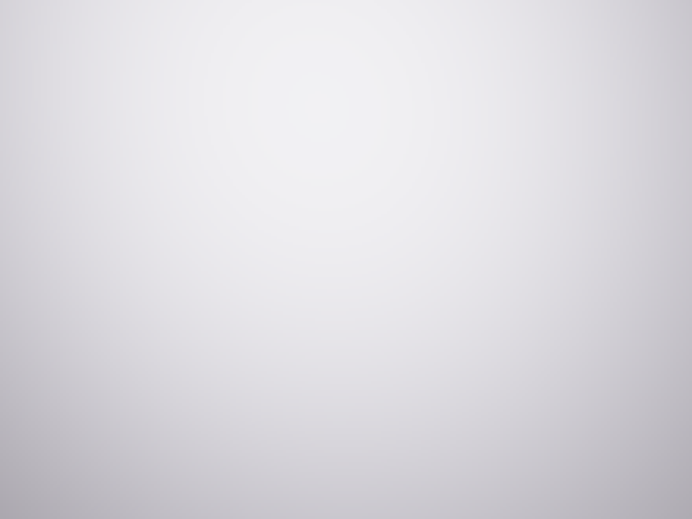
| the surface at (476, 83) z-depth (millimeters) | 379 |
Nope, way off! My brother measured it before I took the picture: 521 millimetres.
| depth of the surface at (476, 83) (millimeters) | 521 |
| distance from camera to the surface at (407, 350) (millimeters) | 571 |
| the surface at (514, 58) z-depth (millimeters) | 518 |
